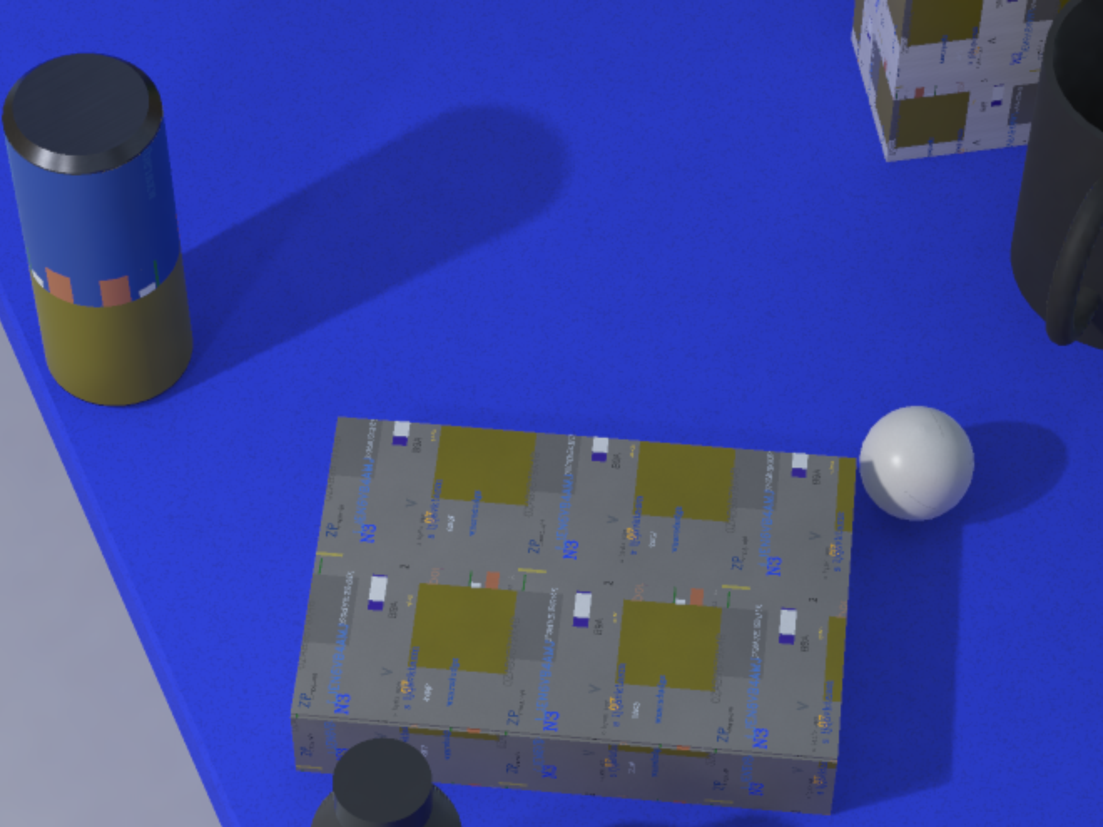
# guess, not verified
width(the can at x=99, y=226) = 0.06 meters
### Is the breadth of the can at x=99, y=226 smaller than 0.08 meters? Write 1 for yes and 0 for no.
1

